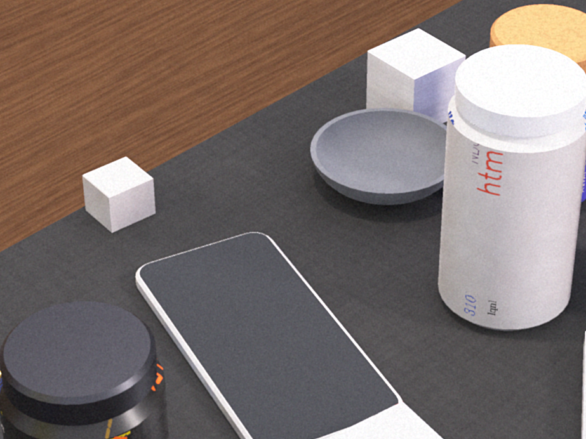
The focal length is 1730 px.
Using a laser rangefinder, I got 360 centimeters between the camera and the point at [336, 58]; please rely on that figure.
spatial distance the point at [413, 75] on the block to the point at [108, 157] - 203 centimeters
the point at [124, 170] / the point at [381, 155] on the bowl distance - 20 centimeters
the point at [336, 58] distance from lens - 360 centimeters
